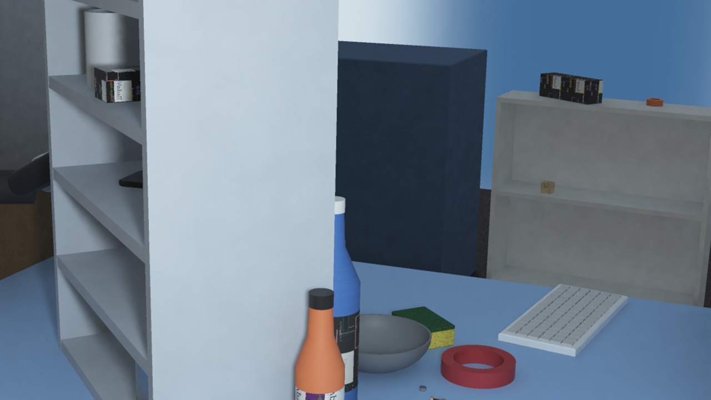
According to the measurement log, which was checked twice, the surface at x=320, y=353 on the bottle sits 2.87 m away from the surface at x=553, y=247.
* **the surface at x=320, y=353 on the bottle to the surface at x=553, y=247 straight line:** 2.87 m.
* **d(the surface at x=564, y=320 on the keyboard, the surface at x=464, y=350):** 0.29 m.
